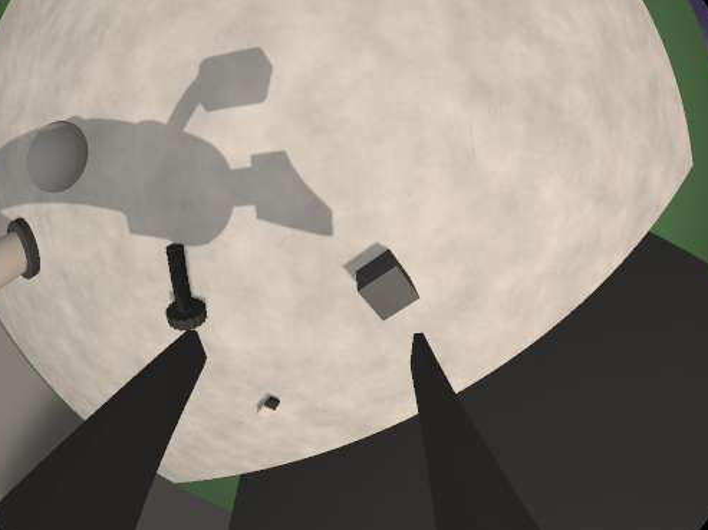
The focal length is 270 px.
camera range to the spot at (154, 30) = 5 in
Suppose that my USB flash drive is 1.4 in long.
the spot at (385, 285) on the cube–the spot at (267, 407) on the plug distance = 8 in
